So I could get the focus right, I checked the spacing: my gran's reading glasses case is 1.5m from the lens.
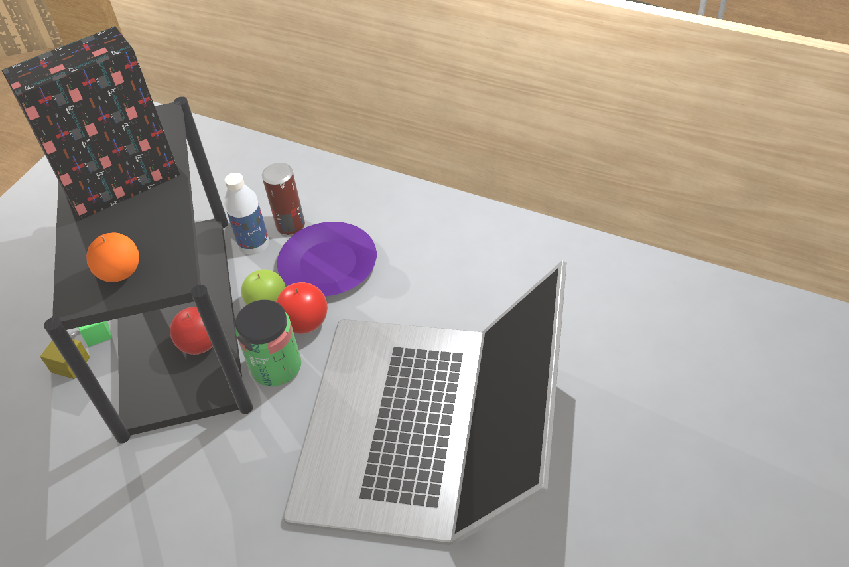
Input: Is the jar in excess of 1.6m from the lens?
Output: Nope
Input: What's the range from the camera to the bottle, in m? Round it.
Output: It's about 1.5m away.
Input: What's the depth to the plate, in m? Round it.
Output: 1.6m or so.
